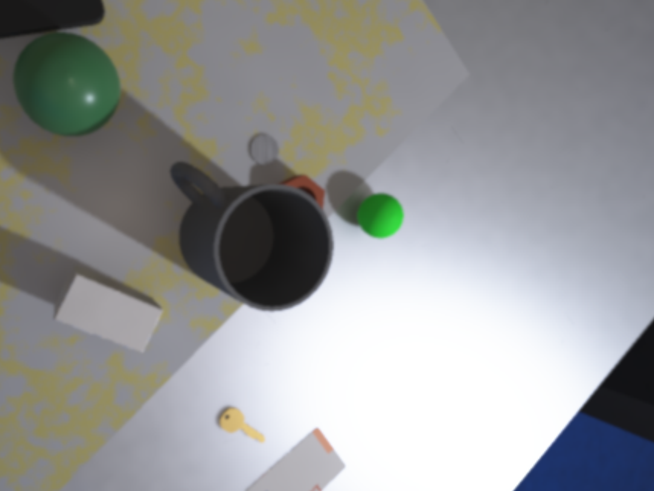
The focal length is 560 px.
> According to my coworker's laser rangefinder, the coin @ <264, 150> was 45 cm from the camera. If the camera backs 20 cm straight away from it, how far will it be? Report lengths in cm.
That comes to 65 cm.
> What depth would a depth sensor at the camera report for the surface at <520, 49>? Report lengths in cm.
It's 56.1 cm away.
